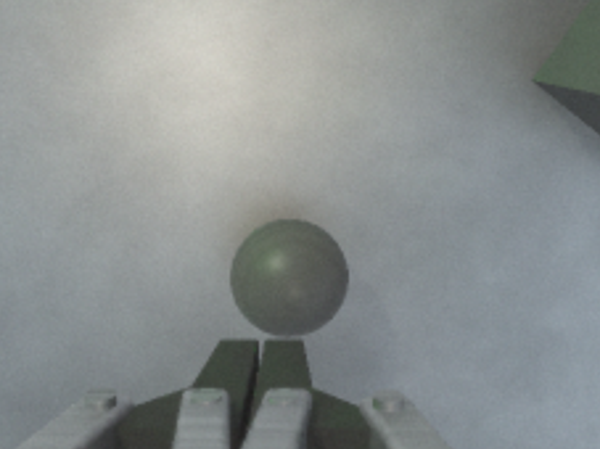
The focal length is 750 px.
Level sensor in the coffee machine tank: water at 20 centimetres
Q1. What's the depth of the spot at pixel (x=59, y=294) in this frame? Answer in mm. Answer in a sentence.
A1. The spot at pixel (x=59, y=294) is at a depth of 264 mm.

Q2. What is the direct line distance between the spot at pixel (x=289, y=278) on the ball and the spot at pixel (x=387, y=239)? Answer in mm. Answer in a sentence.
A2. Measured in 3D, the distance from the spot at pixel (x=289, y=278) on the ball to the spot at pixel (x=387, y=239) is 57 mm.

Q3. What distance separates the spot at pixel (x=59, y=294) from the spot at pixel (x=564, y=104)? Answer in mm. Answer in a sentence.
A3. Between the spot at pixel (x=59, y=294) and the spot at pixel (x=564, y=104), the distance is 192 mm.

